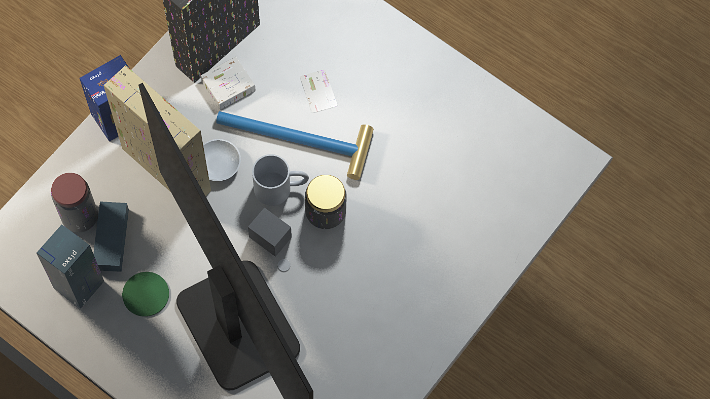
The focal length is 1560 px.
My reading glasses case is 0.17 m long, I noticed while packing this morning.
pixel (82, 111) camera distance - 4.07 m
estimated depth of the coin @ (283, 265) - 3 m
